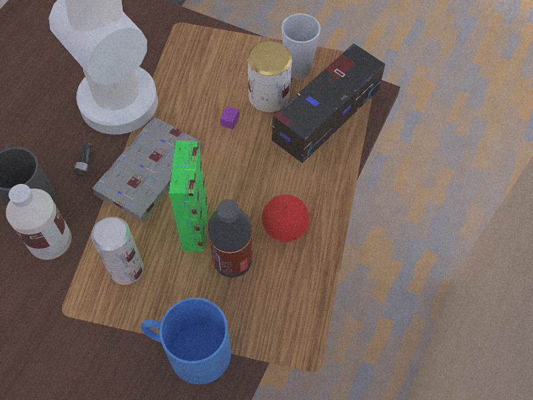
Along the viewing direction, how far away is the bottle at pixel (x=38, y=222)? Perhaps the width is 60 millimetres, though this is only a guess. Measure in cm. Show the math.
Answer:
Real size ~ 6.6 cm
Edge pixels: (18, 233), (56, 207)
Size in pixels = sqrt((56 - 18)**2 + (233 - 207)**2) = 46 px
Focal length ~ 660 px
Depth = focal length * real size / size in pixels = 660 * 6.6 / 46 = 94.7 cm
